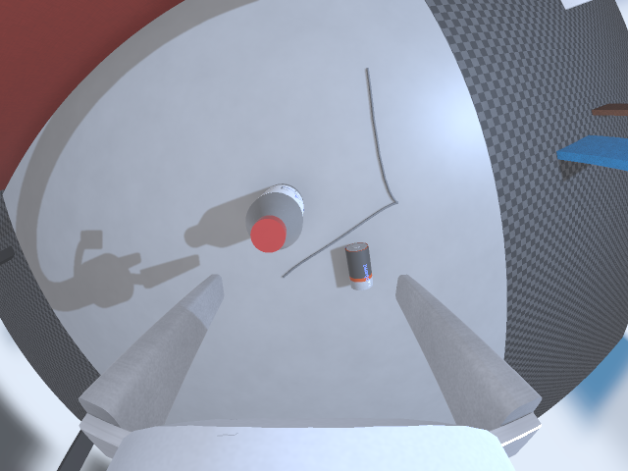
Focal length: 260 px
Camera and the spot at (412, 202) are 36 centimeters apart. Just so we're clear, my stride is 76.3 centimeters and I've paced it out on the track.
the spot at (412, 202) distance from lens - 36 centimeters
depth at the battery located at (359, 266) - 35.1 centimeters
